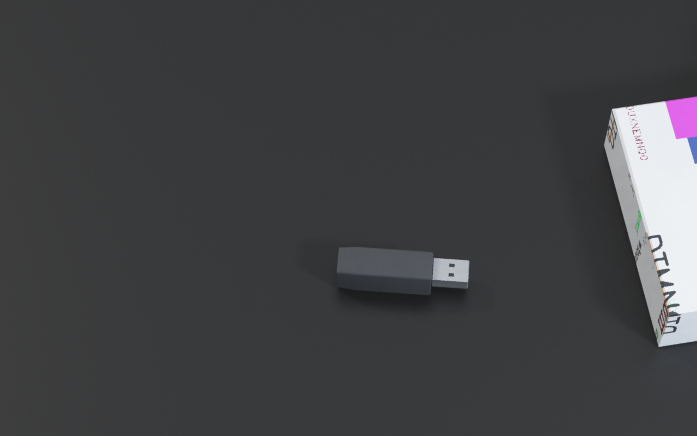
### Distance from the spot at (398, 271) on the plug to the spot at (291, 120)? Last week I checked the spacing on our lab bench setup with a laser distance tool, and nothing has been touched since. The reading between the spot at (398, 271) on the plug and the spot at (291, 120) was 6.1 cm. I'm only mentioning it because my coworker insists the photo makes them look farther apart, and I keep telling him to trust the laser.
6.1 cm

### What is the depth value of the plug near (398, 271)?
51.1 cm

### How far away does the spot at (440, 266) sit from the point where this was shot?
51.4 cm

